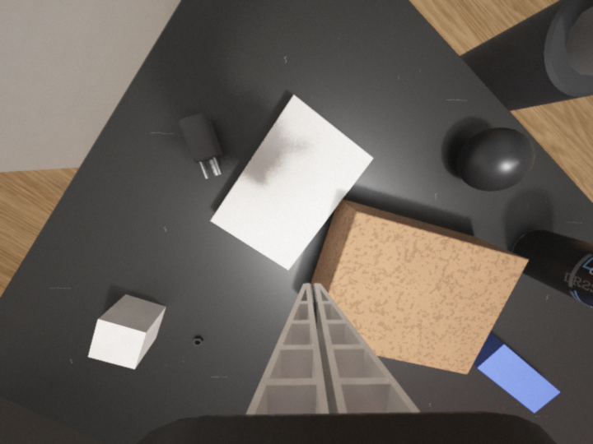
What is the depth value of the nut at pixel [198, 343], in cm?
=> around 29.7 cm
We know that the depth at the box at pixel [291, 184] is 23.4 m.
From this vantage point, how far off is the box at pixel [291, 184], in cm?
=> 23.4 m can't be right. It looks like about 23.4 cm.
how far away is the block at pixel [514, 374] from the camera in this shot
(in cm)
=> around 30.9 cm
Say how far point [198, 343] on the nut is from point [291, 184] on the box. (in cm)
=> around 21.5 cm
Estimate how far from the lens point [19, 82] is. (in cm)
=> around 50.5 cm
